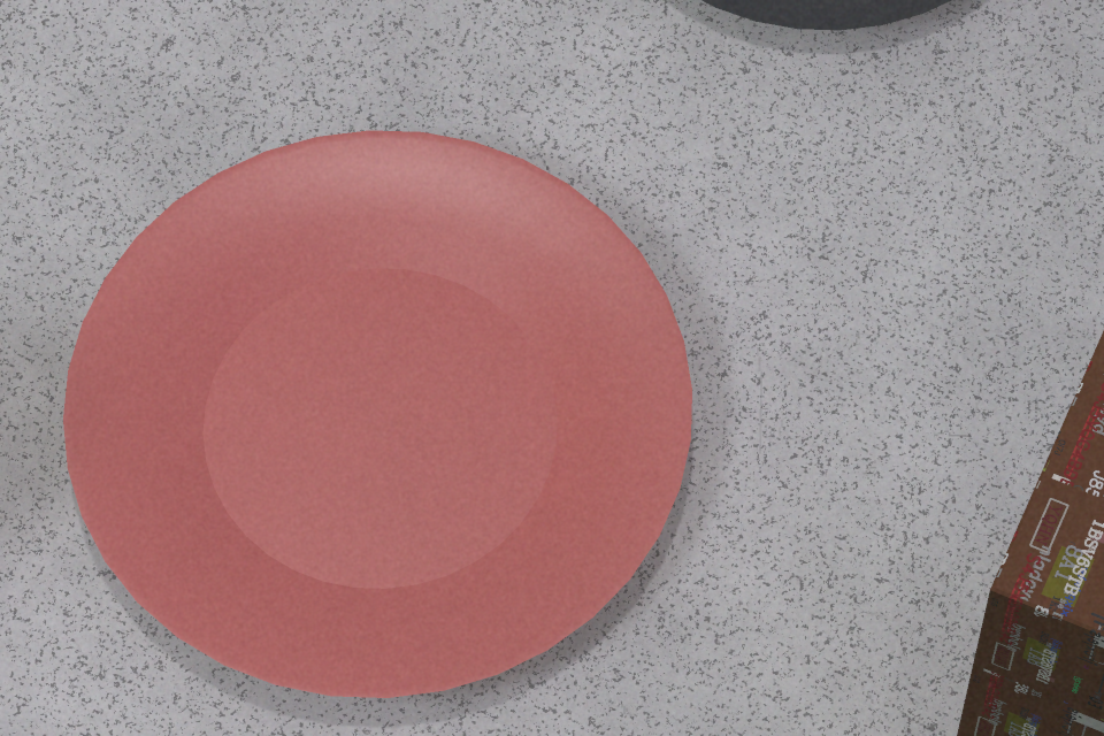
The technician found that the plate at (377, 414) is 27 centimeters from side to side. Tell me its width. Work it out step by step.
Physical span = 27.0 cm (from the question)
So the width is 27.0 cm.
